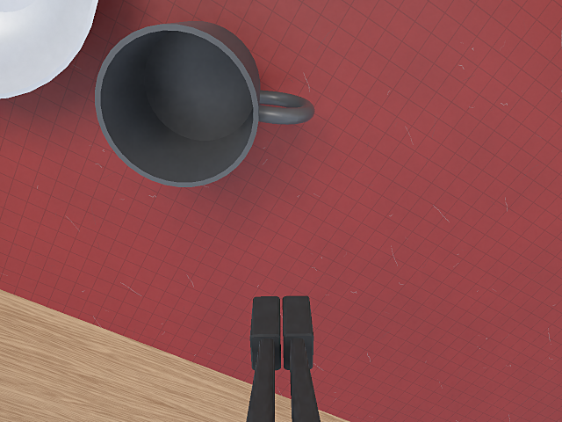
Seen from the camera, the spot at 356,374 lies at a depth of 17.7 inches.
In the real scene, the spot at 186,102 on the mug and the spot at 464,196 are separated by 9.9 inches, point to point.
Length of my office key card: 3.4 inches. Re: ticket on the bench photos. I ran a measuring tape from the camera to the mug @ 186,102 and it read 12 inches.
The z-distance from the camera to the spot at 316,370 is 17.2 inches.
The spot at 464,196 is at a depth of 13.9 inches.
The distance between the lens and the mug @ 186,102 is 12 inches.
